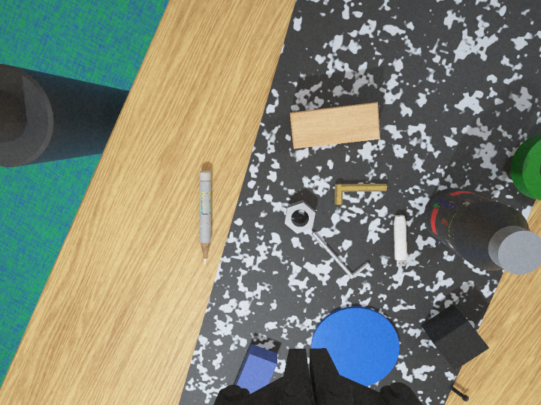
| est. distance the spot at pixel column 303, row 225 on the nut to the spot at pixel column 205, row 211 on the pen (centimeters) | 9.2 |
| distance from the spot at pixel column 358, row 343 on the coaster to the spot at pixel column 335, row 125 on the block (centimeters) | 21.7 |
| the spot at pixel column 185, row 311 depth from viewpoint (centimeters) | 40.4 |
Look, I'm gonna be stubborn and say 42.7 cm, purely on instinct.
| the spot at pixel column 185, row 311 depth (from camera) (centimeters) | 40.4 |
